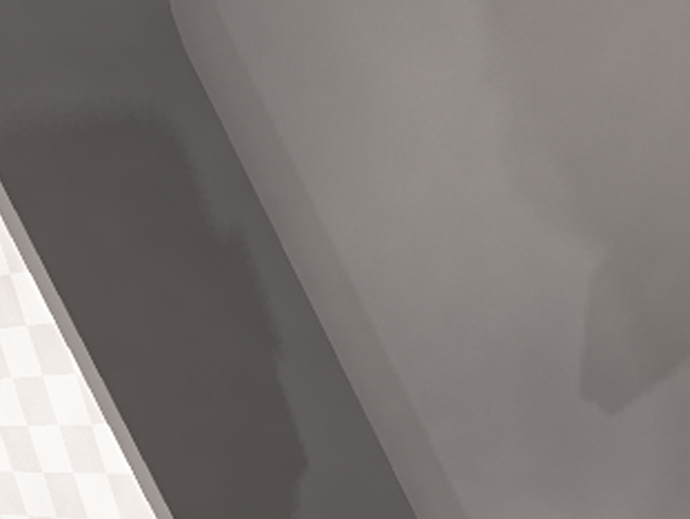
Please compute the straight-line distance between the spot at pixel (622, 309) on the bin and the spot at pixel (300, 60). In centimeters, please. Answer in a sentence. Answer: The straight-line distance between the spot at pixel (622, 309) on the bin and the spot at pixel (300, 60) is 7.8 centimeters.
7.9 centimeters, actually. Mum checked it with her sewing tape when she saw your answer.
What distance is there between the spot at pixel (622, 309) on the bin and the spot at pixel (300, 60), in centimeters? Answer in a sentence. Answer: From the spot at pixel (622, 309) on the bin to the spot at pixel (300, 60) it is 7.9 centimeters.
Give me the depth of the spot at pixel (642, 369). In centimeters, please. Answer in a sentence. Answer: The range from the camera to the spot at pixel (642, 369) is 16.2 centimeters.
